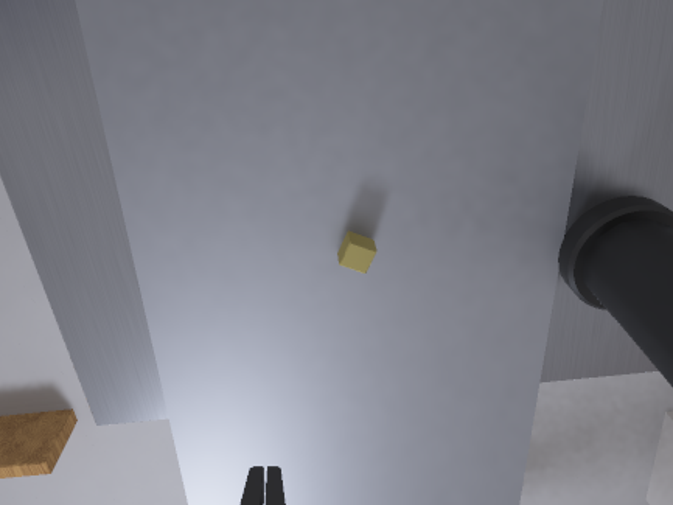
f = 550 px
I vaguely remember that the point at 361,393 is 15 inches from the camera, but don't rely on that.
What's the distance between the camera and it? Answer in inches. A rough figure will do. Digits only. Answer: 19
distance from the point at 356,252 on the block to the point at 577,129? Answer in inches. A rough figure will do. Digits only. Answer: 7
